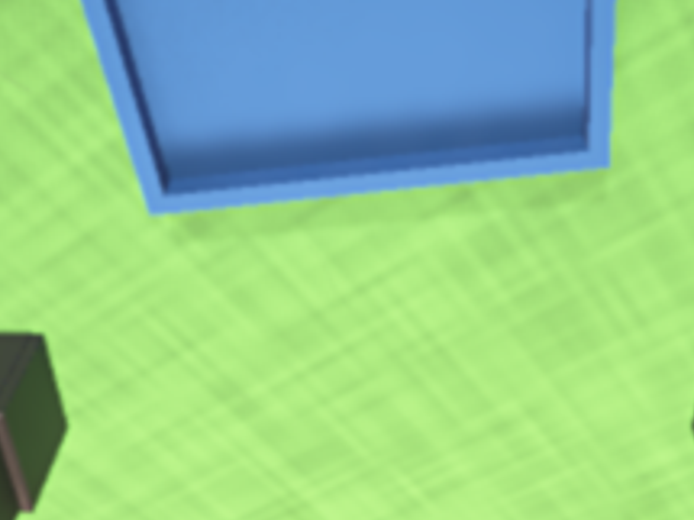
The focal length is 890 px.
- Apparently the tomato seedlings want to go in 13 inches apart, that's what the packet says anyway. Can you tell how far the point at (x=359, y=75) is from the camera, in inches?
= 7.3
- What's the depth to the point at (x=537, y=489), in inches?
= 10.2
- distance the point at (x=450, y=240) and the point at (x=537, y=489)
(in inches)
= 3.6
